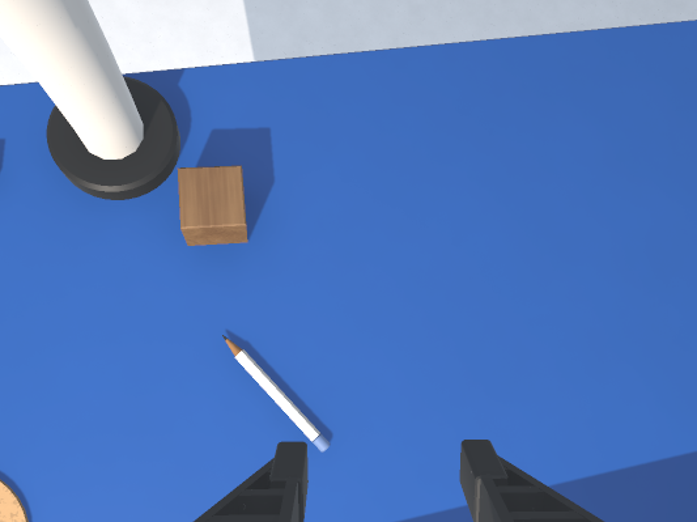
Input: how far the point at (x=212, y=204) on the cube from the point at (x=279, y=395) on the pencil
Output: Estimated: 139 millimeters.
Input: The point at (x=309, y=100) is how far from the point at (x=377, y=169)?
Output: Just about 77 millimeters.
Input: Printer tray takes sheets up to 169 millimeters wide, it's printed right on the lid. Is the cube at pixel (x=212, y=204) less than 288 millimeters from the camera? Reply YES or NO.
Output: NO
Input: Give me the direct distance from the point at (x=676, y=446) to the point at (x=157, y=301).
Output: I get 405 millimeters.
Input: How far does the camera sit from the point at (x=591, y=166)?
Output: 506 millimeters or so.
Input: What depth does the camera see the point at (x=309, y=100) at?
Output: It's roughly 485 millimeters from the lens.
